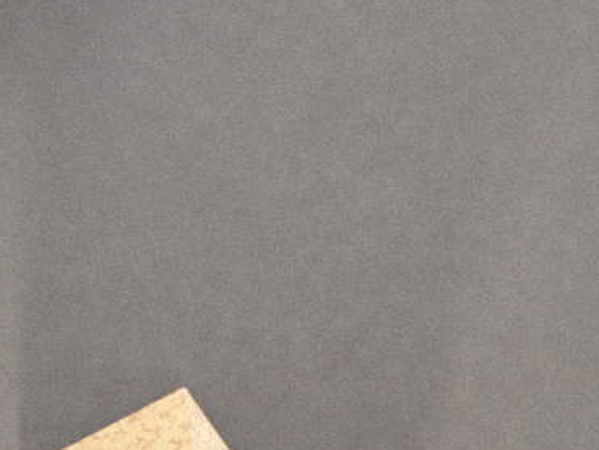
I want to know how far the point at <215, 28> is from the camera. 12.7 cm.
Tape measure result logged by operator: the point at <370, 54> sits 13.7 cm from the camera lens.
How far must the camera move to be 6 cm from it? 7.7 cm.
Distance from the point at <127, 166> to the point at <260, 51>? 2.5 cm.
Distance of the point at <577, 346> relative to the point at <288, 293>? 5 cm.
